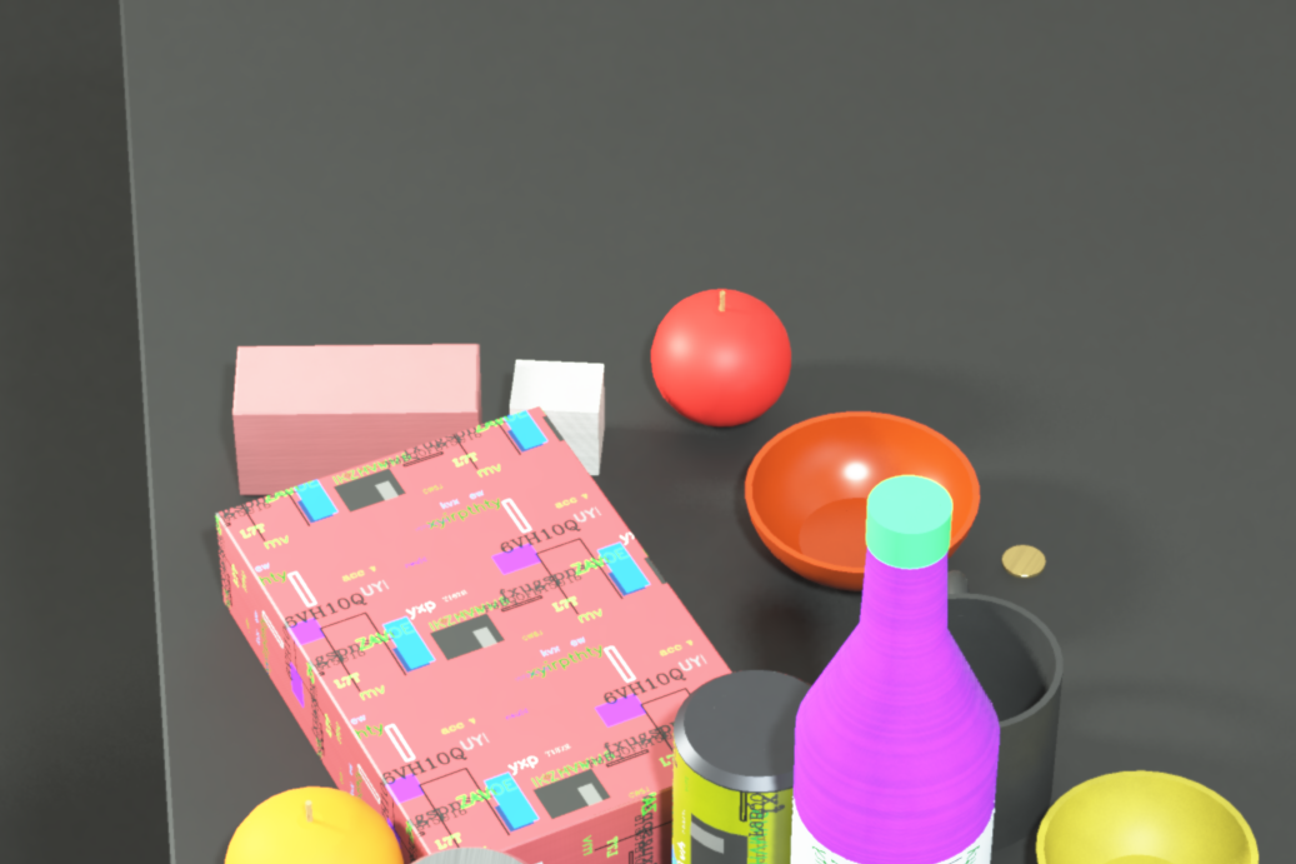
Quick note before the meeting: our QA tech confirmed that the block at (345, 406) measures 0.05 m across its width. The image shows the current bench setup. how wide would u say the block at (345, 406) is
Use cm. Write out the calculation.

Physical span = 5.0 cm (given)
So the width is 5.0 cm.
